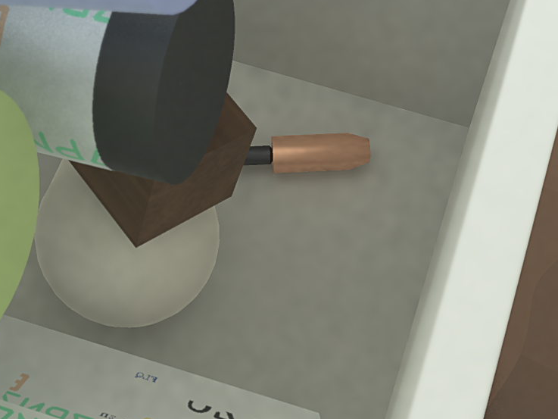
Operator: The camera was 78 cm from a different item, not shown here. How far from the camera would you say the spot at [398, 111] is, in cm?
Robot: 43.3 cm.
